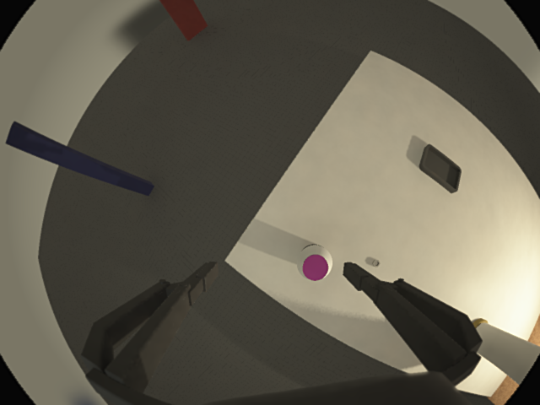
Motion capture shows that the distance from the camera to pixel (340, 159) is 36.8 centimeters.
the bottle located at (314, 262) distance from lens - 20.7 centimeters
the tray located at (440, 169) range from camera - 31.1 centimeters
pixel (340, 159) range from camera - 36.8 centimeters
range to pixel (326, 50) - 119.1 centimeters
